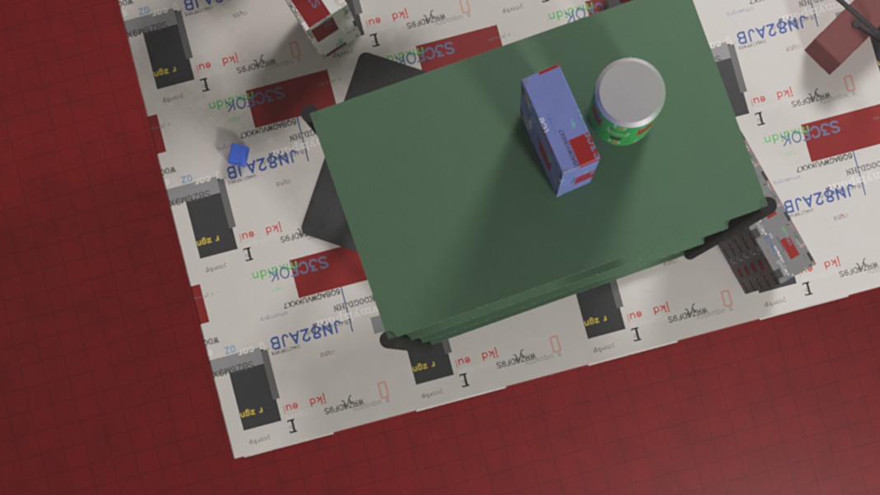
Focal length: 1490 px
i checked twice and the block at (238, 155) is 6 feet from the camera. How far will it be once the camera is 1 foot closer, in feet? 5 feet.
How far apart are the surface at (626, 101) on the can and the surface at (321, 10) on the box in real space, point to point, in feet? 2 feet.
